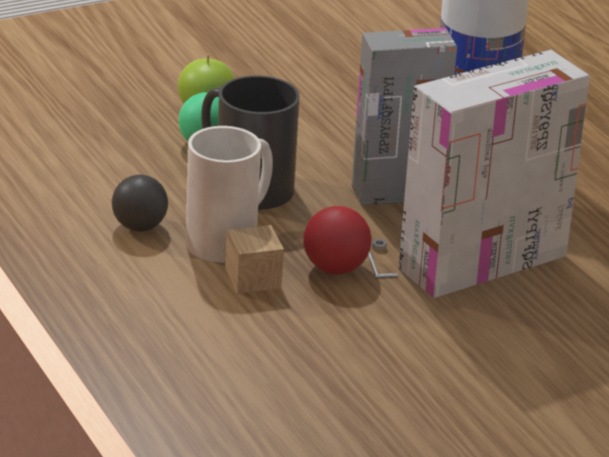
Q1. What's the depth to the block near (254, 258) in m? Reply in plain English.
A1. Around 2.24 metres.

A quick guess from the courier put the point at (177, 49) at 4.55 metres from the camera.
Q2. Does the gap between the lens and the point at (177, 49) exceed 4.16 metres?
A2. No.

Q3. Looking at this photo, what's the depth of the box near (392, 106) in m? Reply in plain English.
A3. About 2.36 metres.

